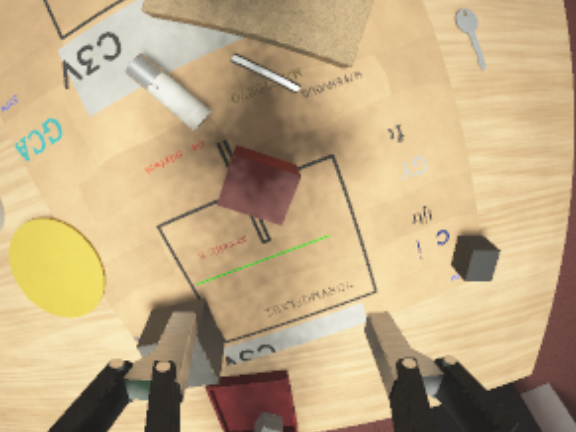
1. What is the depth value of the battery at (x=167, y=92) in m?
0.225 m
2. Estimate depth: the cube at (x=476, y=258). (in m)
0.273 m
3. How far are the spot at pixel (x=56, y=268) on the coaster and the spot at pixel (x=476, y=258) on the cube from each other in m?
0.362 m
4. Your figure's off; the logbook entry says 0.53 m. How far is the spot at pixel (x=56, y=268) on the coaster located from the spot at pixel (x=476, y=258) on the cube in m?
0.53 m
